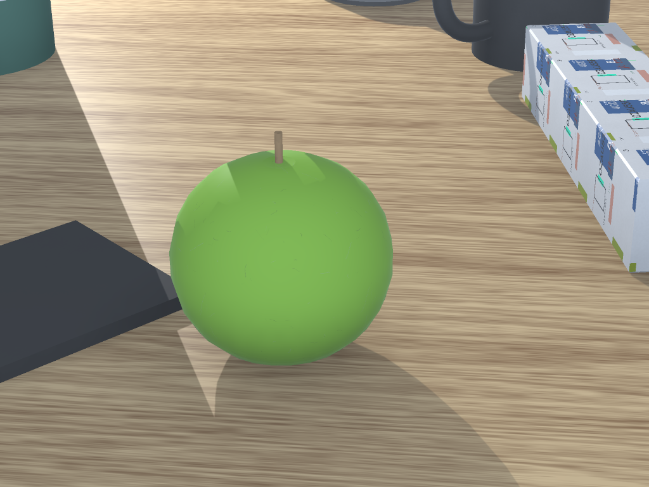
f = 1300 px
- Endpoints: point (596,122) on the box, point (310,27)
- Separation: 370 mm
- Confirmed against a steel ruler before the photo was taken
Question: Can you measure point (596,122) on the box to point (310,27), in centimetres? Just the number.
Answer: 37

